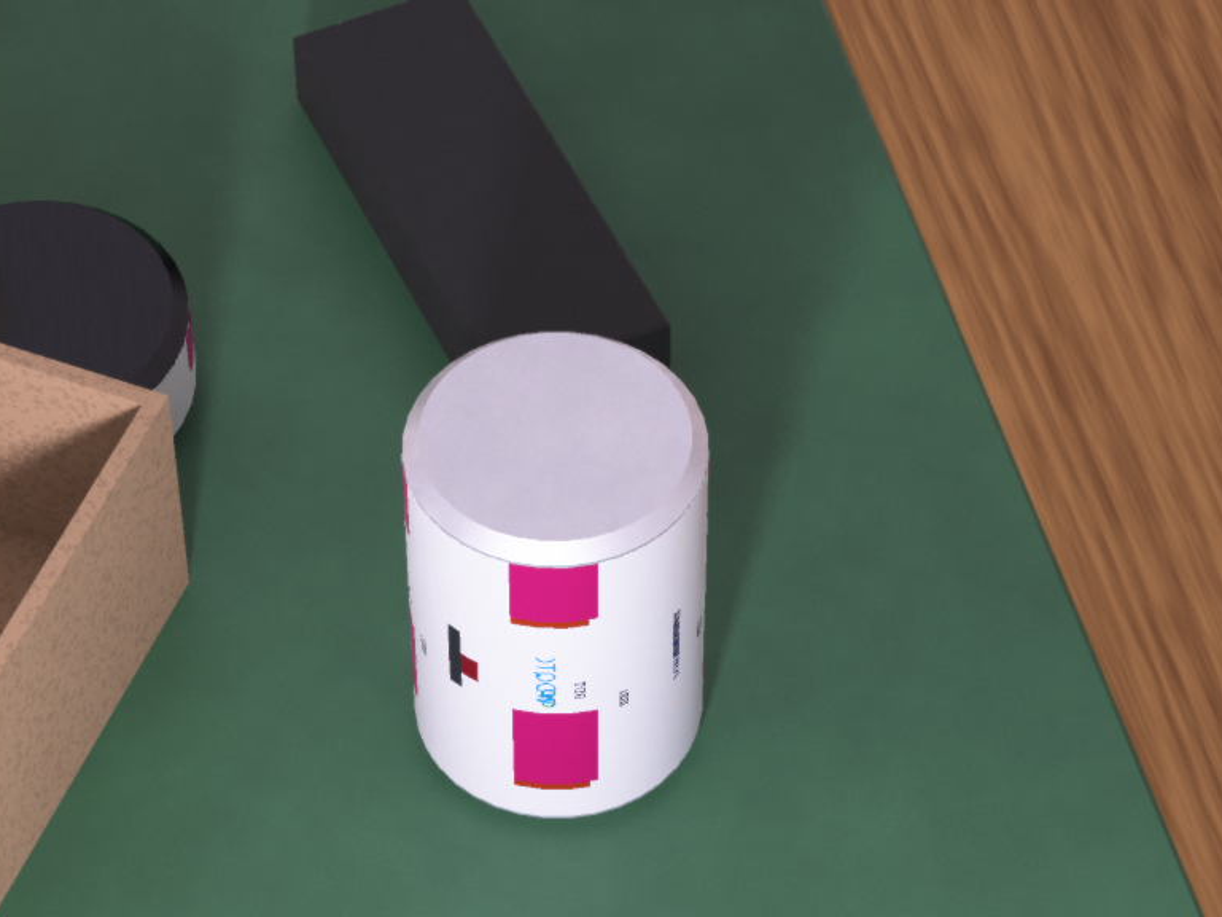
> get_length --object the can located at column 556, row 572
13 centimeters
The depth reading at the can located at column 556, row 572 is 115 centimeters.
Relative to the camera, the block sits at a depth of 134 centimeters.
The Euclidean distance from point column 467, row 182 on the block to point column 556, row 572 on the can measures 22 centimeters.
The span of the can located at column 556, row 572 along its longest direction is 13 centimeters.
